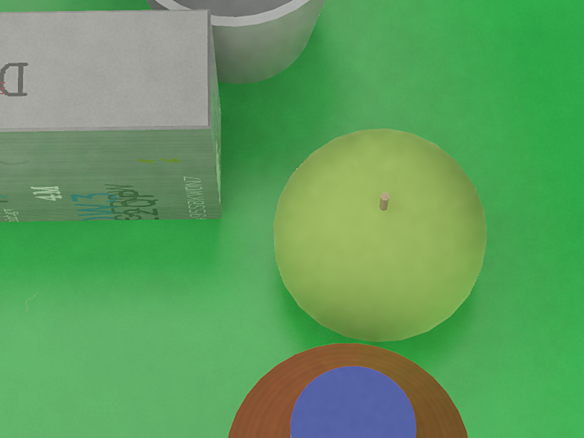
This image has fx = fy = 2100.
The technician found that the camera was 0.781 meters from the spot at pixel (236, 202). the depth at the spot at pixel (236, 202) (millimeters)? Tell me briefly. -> Depth: 781 mm.
